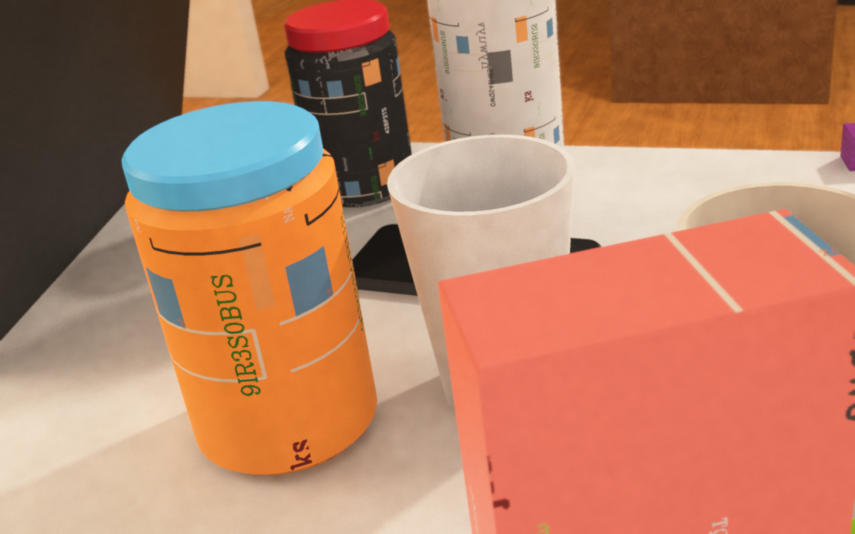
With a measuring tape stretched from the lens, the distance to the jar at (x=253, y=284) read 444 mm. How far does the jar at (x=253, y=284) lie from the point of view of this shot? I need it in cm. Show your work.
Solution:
Distance from the camera ≈ 44.4 cm (as stated)
There's nothing to calculate: the depth is 44.4 cm.
